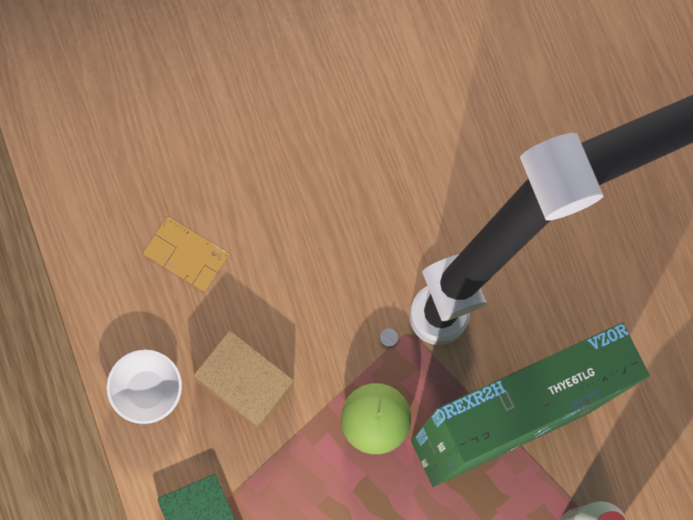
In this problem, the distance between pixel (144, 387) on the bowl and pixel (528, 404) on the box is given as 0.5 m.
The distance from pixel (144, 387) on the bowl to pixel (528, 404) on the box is 0.5 m.
